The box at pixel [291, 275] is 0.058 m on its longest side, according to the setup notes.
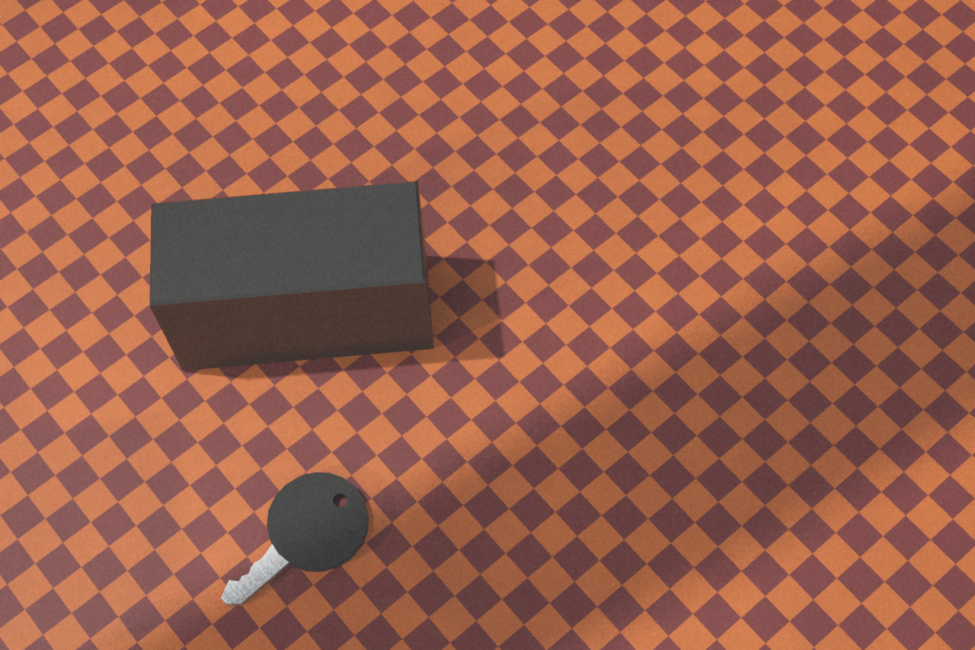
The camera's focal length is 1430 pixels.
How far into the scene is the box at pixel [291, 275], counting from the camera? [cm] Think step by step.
Real size = 5.8 cm (as stated)
Edges: (150, 288), (426, 265)
Size in the image = sqrt((426 - 150)**2 + (288 - 265)**2) = 277 px
Distance from the camera = focal length * real size / size in the image = 1430 * 5.8 / 277 = 29.9 cm
